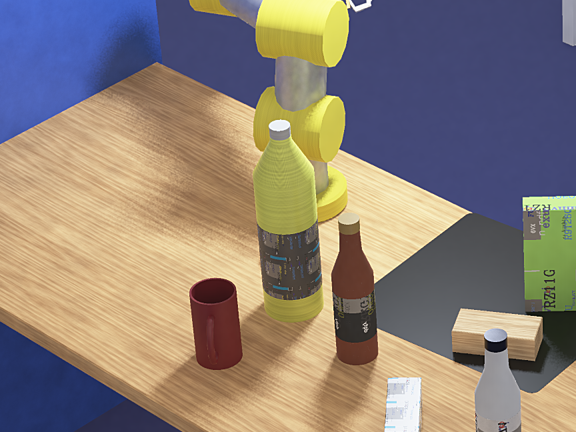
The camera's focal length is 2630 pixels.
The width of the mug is 0.07m.
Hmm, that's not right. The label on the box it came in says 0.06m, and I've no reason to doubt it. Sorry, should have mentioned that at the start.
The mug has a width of 0.06m.
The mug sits 3.41m from the camera.
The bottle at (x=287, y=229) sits 3.45m from the camera.
